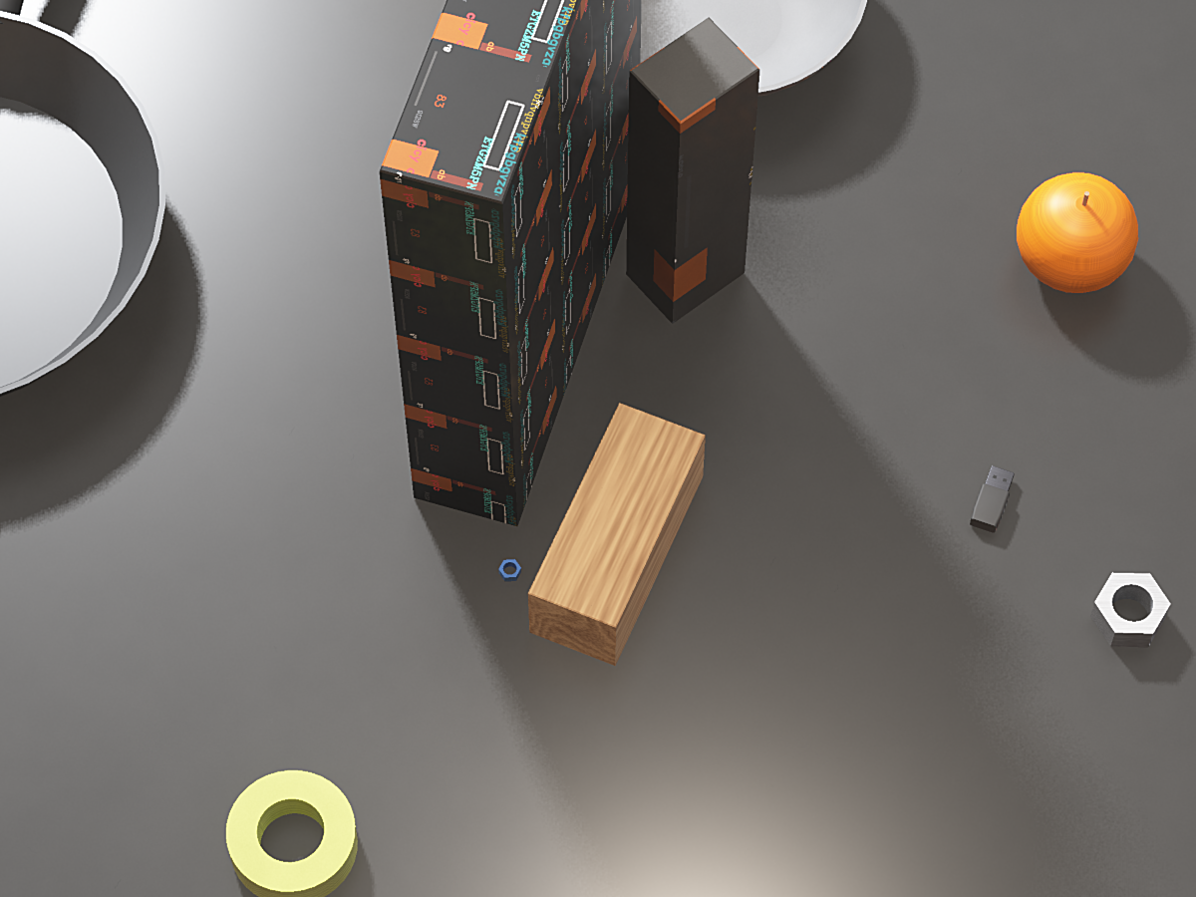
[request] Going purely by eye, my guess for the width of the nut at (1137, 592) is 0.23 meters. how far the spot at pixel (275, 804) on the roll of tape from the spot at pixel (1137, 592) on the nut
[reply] 0.43 meters
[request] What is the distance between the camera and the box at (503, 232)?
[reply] 1.46 meters
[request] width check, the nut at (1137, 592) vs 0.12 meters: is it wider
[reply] no
